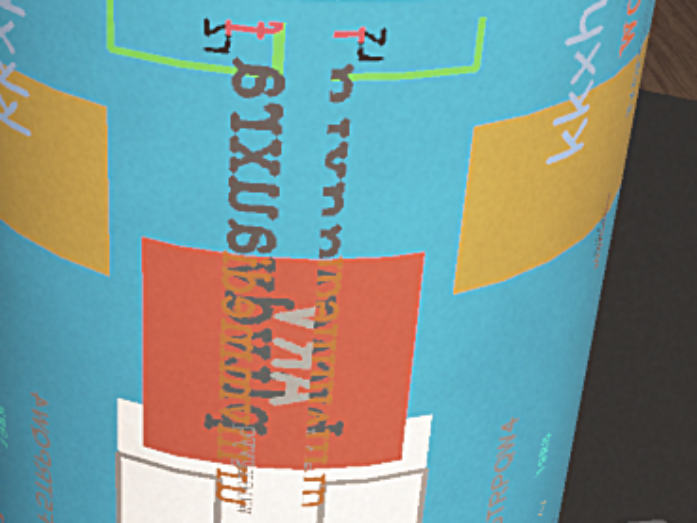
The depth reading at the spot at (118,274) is 169 mm.
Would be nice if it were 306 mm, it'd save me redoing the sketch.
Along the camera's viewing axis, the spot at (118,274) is 169 mm out.
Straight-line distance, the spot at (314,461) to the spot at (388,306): 22 mm.
